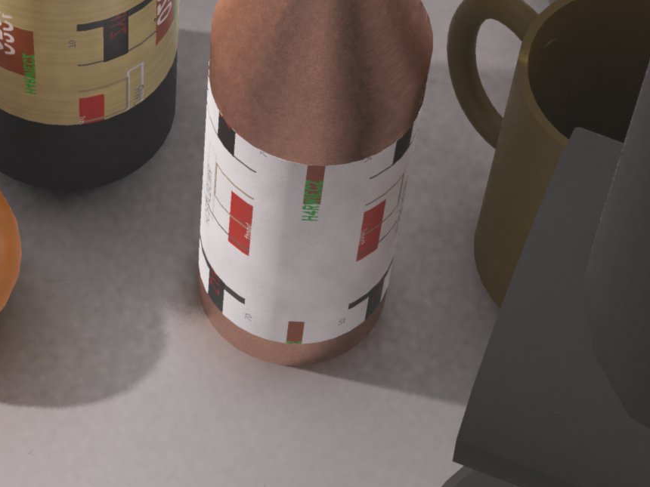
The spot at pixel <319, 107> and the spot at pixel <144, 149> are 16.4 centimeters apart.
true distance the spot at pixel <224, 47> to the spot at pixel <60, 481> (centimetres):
16.6
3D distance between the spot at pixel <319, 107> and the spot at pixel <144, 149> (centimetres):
16.4
